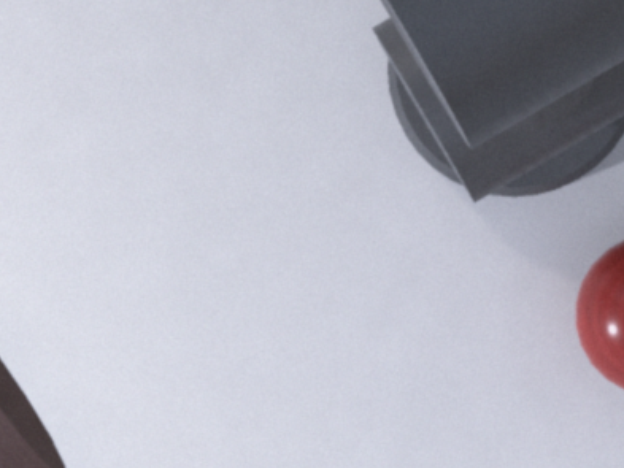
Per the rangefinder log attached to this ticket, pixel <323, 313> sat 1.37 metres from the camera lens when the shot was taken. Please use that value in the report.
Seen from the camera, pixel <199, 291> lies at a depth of 1.37 metres.
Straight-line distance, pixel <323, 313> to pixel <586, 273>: 0.1 metres.
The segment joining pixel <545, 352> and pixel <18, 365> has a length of 0.2 metres.
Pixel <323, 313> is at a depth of 1.37 metres.
